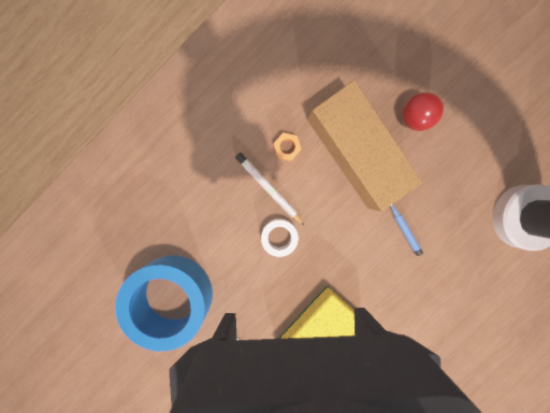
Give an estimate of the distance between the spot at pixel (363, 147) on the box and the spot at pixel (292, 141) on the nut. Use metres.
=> Approximately 0.091 m.
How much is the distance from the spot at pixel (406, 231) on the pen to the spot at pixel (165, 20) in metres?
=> Approximately 1.106 m.
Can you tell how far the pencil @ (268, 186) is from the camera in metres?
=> Approximately 0.364 m.
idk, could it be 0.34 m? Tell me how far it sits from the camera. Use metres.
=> Approximately 0.364 m.
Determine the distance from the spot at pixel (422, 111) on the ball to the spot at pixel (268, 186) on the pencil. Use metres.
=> Approximately 0.21 m.
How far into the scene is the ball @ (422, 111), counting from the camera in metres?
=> Approximately 0.327 m.
